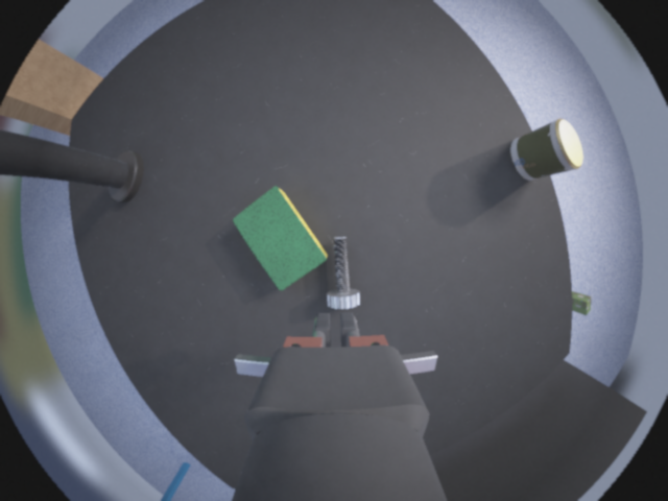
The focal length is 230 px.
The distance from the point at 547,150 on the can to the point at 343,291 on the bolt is 336 millimeters.
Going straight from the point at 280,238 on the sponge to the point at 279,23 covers 386 millimeters.
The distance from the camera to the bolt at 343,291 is 253 millimeters.
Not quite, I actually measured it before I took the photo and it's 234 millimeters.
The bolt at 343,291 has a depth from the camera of 234 millimeters.
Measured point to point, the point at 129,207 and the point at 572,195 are 2122 millimeters apart.
